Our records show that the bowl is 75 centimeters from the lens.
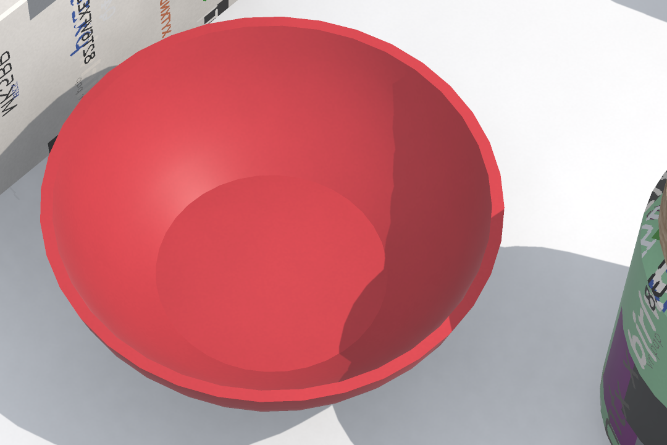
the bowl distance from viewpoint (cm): 75
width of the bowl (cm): 15
